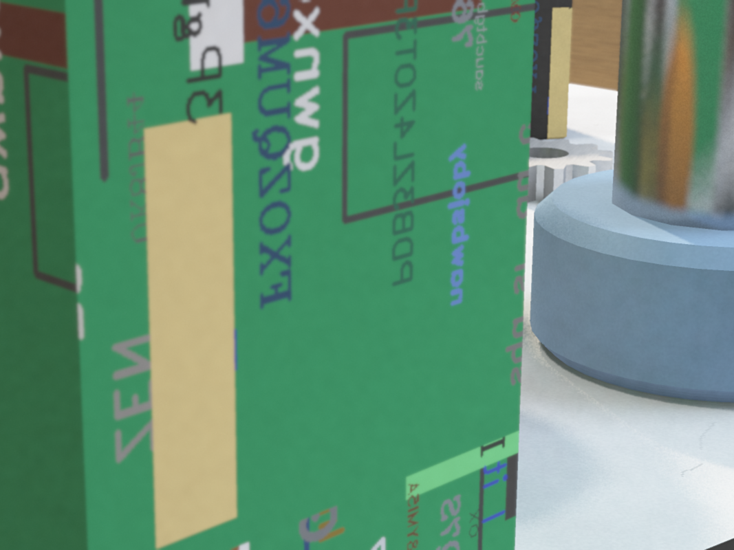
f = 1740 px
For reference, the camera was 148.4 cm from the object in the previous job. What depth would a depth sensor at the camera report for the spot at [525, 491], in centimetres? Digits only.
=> 33.2
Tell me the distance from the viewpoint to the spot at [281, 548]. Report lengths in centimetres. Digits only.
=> 17.3
